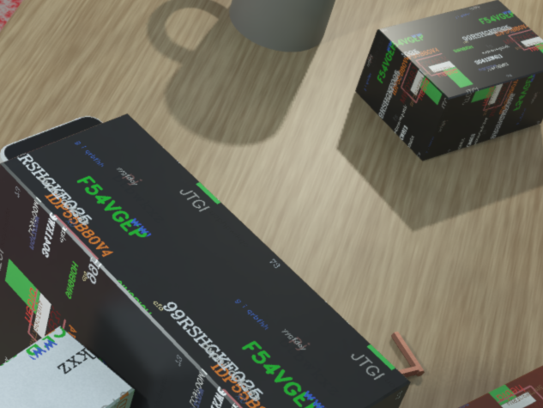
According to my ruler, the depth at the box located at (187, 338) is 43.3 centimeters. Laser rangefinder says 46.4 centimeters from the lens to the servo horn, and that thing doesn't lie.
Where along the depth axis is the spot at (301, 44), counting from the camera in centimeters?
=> about 85.1 centimeters
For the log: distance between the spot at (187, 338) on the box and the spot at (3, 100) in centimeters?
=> about 36 centimeters
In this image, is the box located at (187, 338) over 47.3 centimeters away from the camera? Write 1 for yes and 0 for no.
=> 0
